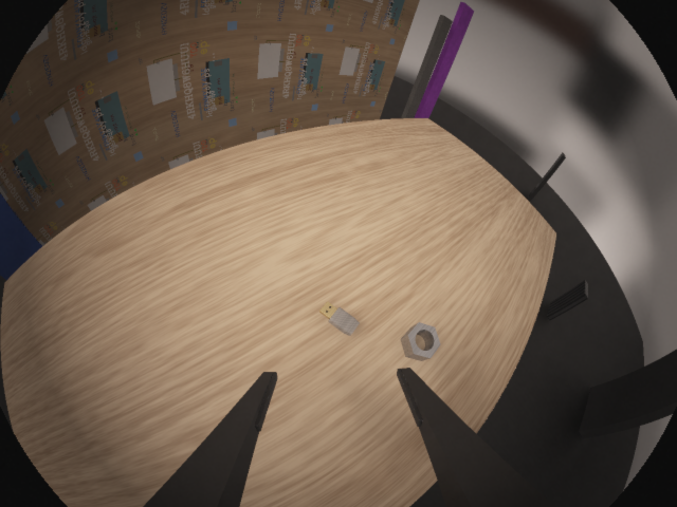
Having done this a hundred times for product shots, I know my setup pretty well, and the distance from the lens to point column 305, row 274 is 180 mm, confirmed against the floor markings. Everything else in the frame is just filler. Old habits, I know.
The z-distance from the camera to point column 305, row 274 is 180 mm.
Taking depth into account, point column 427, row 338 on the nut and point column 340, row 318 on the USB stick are 71 mm apart.
